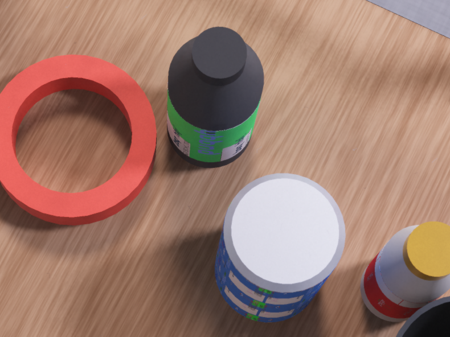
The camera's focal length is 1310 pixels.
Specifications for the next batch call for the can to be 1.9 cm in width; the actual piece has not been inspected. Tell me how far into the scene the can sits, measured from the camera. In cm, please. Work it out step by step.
Real size: about 6.4 cm
Edge pixels: (226, 211), (324, 281)
Apparent size = sqrt((324 - 226)^2 + (281 - 211)^2) = 120 px
Distance = focal length * real size / apparent size = 1310 * 6.4 / 120 = 69.9 cm
